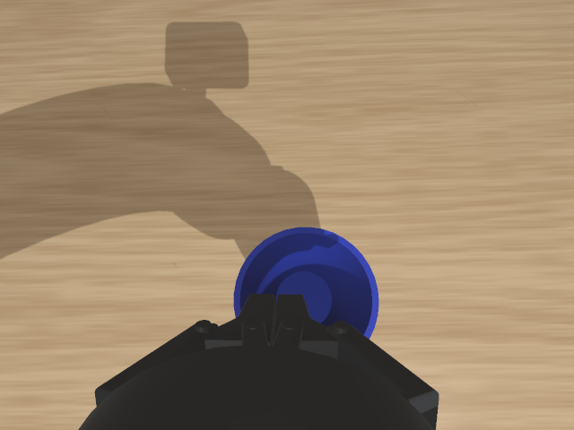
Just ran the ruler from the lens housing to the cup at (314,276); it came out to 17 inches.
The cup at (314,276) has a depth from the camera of 17 inches.
